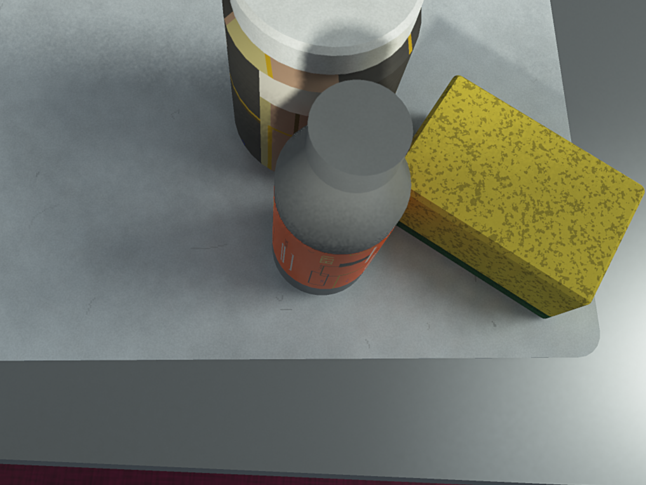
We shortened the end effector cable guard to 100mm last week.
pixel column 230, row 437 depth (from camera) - 250mm.
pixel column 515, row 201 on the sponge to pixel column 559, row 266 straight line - 34mm.
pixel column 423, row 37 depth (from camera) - 318mm.
